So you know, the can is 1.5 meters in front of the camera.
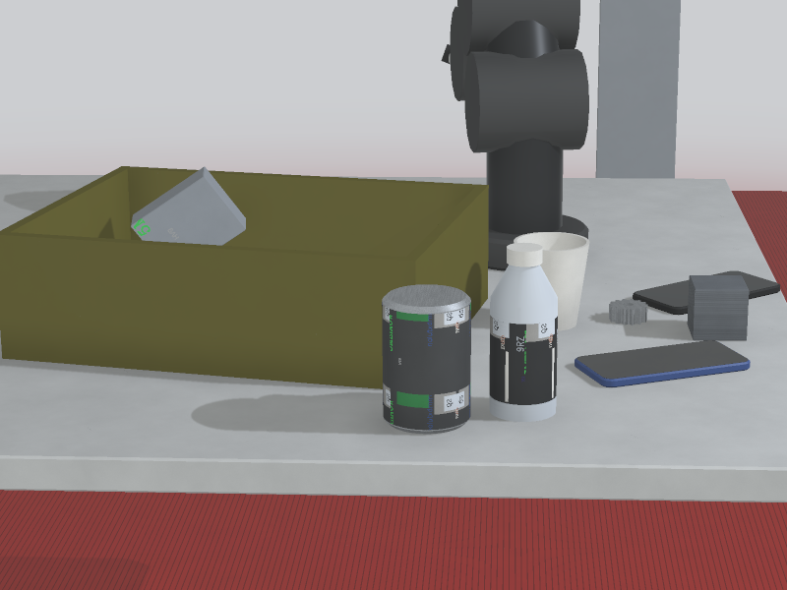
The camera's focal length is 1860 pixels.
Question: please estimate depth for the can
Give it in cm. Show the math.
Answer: Depth ≈ 150.0 cm, as given
Answer: 150.0 cm
